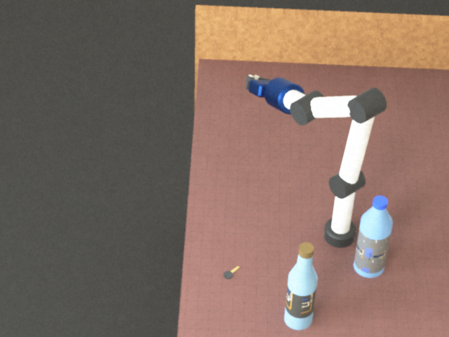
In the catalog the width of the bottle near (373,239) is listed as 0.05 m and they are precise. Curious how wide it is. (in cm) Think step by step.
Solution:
Actual span = 5.0 cm (as stated)
Answer: 5.0 cm
